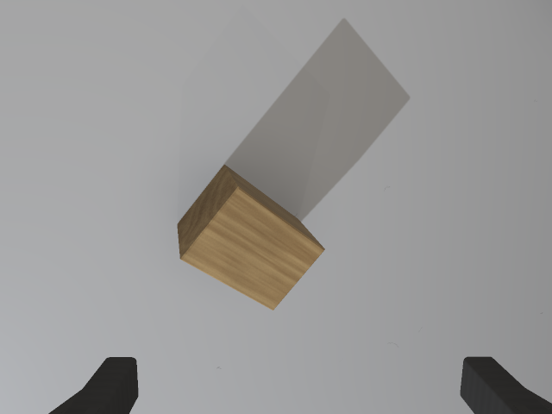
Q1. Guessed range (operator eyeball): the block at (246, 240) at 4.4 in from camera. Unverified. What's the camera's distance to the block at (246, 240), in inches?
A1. 6.6

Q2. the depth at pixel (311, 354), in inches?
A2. 10.5

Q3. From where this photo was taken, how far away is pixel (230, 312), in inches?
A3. 9.1

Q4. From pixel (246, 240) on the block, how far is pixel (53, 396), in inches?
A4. 6.5

